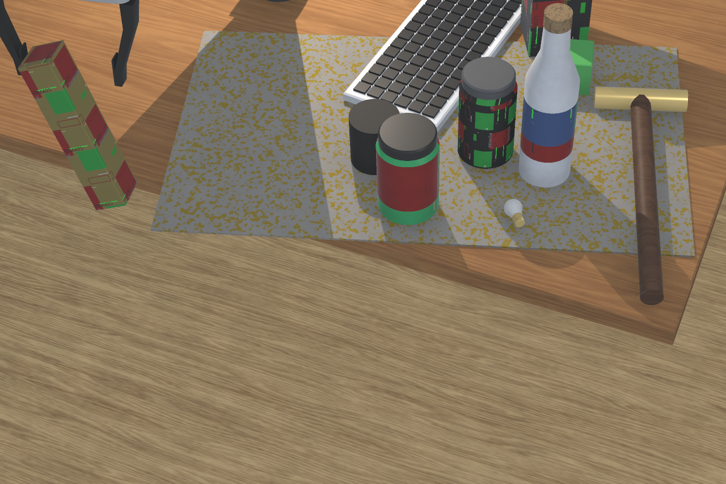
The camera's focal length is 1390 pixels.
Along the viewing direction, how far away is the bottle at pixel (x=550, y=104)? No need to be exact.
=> 1.5 m
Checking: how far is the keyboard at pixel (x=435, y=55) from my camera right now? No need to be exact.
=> 1.7 m
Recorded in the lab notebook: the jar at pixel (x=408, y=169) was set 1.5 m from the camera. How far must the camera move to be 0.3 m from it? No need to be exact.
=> 1.2 m
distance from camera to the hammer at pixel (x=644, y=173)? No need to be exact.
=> 1.6 m
